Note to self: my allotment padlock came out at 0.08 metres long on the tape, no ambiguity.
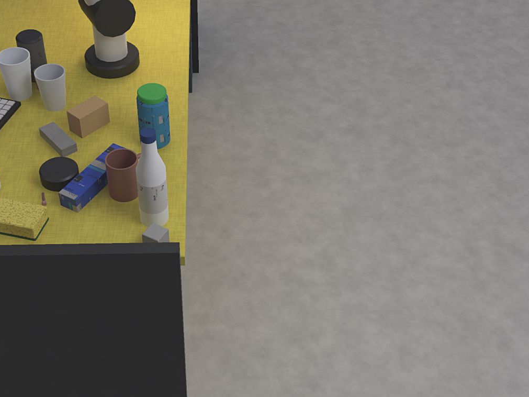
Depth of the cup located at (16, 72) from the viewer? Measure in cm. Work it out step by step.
Real span: about 13.0 cm
Opposite edges: (10, 48), (27, 98)
Span in pixels = sqrt((27 - 10)^2 + (98 - 48)^2) = 53 px
Focal length: about 800 px
Depth = focal length * real span / span in pixels = 800 * 13.0 / 53 = 196.2 cm
